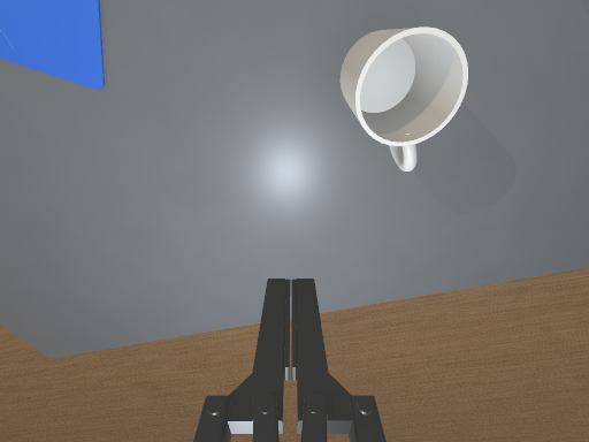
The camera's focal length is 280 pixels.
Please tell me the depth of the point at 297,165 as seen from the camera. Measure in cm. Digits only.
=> 29.9
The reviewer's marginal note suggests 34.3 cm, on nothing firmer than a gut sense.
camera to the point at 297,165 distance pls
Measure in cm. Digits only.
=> 29.9
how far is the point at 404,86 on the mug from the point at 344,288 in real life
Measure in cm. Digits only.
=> 27
